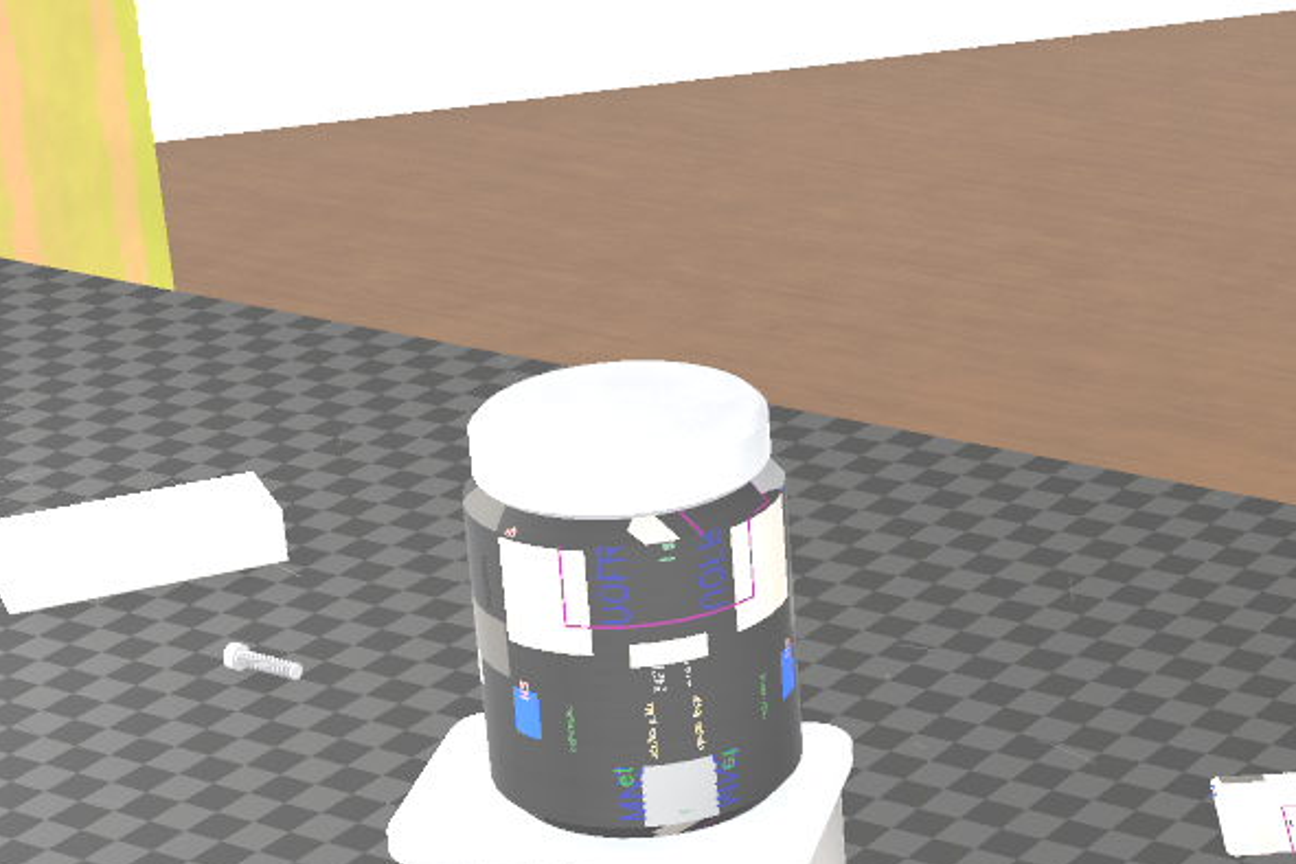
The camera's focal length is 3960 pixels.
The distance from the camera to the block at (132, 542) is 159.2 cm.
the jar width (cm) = 8.8
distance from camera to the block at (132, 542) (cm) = 159.2
